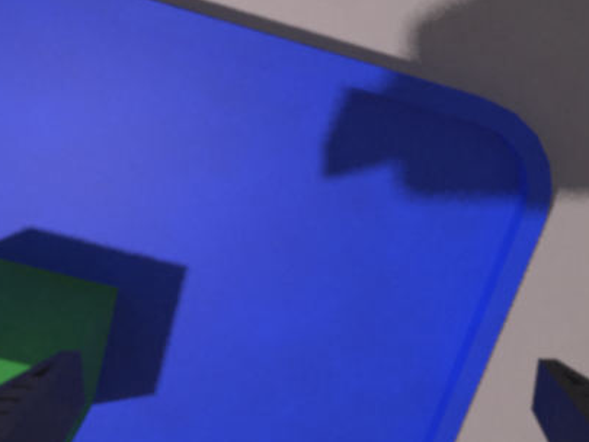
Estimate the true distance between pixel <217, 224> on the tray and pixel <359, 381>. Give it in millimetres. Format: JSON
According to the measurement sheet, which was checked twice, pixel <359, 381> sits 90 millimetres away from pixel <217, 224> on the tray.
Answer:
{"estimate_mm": 90}
